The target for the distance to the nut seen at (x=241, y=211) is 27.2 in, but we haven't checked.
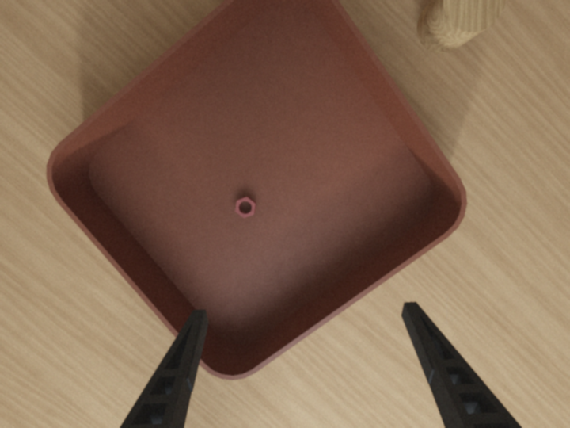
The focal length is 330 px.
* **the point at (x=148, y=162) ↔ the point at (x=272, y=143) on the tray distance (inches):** 3.4
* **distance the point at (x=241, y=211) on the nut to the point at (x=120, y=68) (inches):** 4.9
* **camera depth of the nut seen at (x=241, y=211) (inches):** 9
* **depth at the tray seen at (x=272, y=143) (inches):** 8.9
